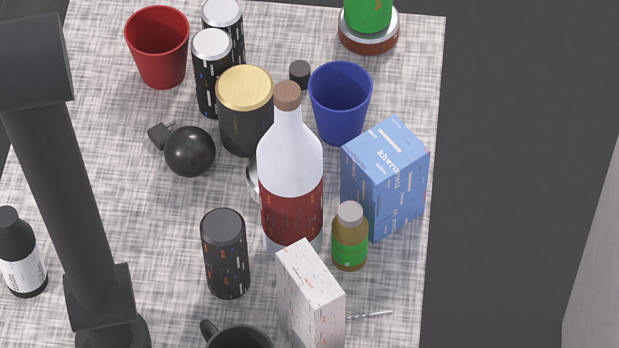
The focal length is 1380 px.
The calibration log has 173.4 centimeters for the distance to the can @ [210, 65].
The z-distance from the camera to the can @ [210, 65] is 173.4 centimeters.
